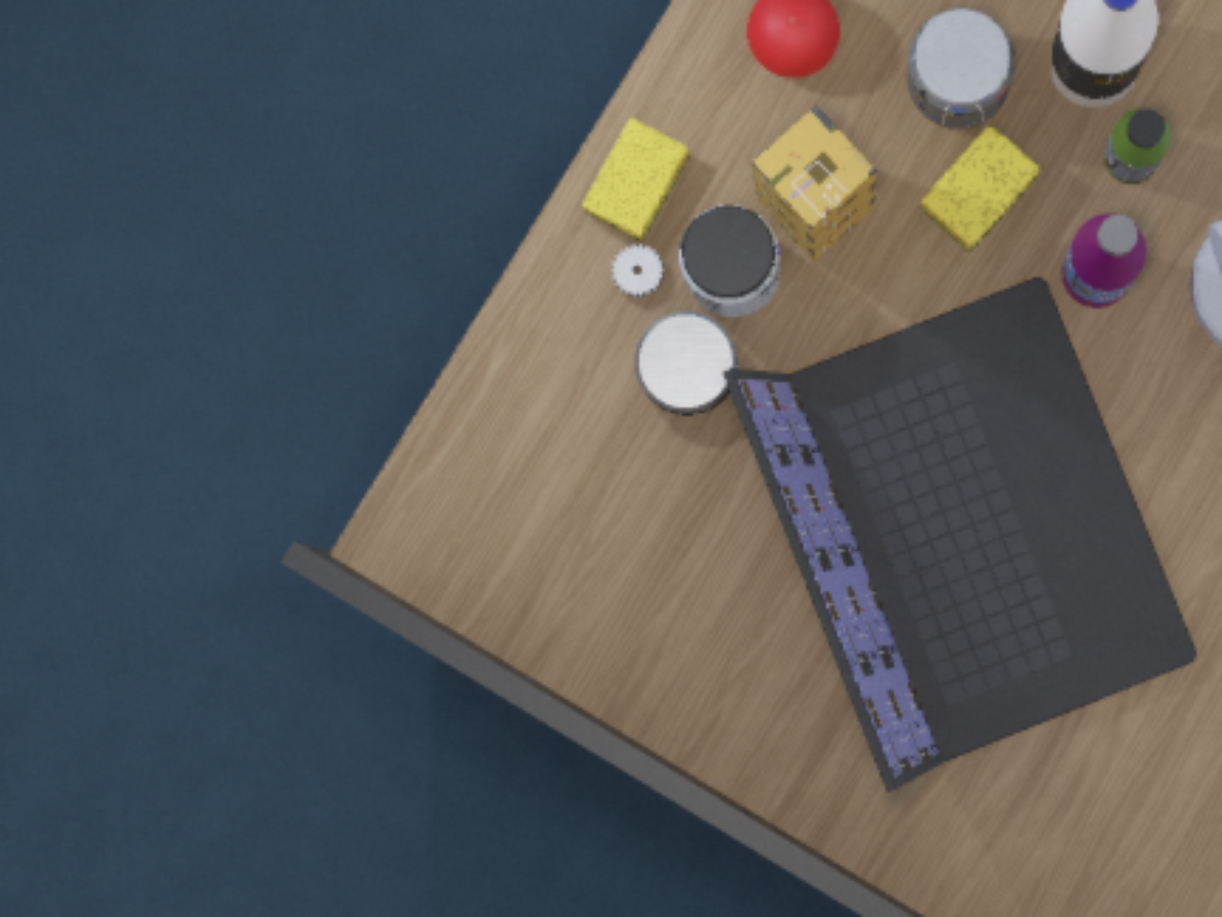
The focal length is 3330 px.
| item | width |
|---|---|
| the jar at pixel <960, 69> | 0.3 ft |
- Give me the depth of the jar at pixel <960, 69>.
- The scene depth at the jar at pixel <960, 69> is 9.8 ft.
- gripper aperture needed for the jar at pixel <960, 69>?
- The jar at pixel <960, 69> has a width of 0.3 ft.
